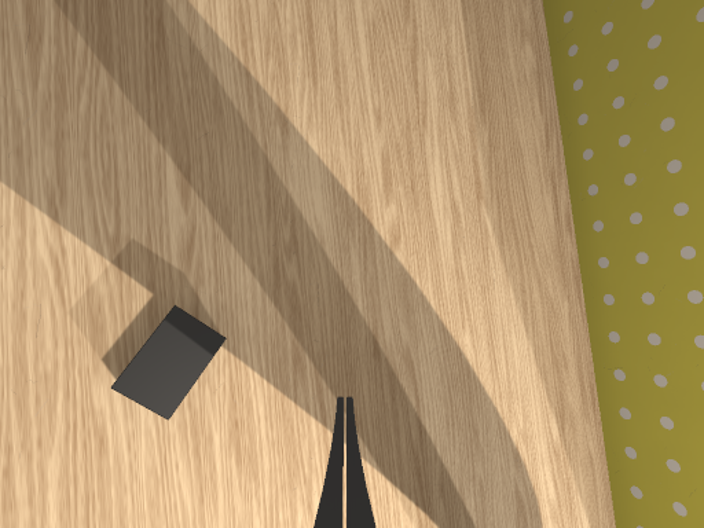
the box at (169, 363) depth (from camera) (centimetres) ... 35.4
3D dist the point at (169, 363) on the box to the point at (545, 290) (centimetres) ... 50
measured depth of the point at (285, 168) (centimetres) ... 45.8
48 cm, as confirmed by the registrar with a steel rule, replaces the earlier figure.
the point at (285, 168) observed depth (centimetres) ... 48
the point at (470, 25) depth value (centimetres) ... 62.2
